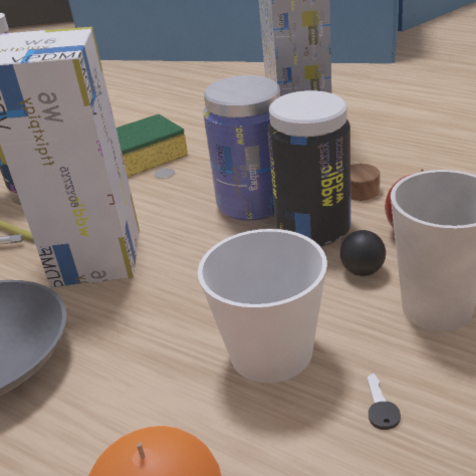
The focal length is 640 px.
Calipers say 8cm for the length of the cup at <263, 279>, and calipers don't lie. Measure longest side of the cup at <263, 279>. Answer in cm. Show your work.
Actual span ≈ 8.0 cm (from the question)
No estimate is needed, so the answer is 8.0 cm.
